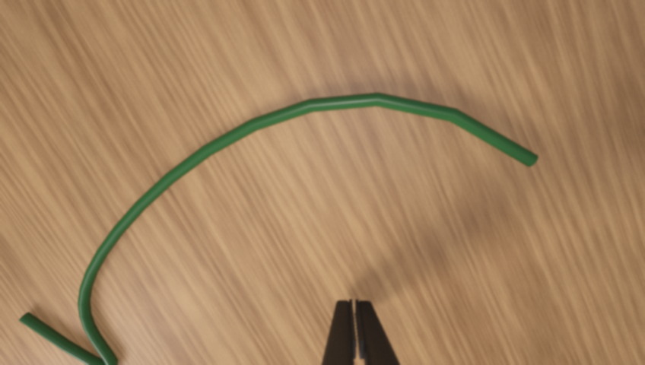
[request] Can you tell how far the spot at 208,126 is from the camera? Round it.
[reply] roughly 5in
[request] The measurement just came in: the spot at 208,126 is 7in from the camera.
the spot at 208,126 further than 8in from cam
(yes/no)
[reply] no
